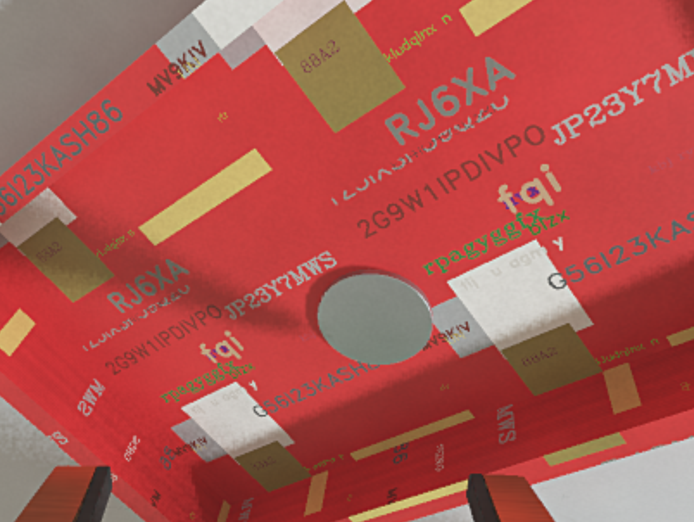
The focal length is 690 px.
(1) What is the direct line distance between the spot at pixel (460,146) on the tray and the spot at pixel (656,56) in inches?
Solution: 1.3 inches
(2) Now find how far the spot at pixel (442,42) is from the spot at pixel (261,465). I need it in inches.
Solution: 4.5 inches
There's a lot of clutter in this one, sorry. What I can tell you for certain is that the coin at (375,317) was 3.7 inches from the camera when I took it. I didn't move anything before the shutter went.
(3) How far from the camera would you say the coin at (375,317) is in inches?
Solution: 3.7 inches
